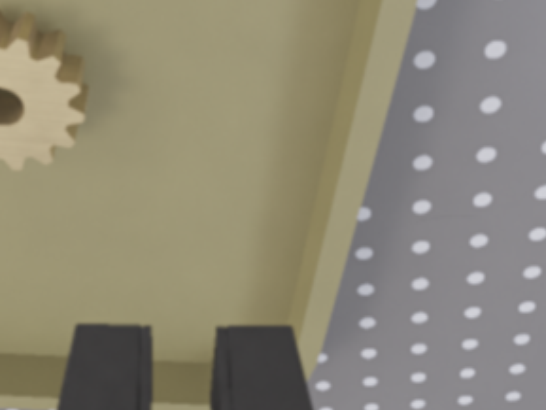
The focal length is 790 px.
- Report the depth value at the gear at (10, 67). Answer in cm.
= 18.9
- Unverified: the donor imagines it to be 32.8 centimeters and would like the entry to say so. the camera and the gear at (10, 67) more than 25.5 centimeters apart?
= no
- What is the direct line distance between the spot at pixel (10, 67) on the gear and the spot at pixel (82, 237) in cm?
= 7.5
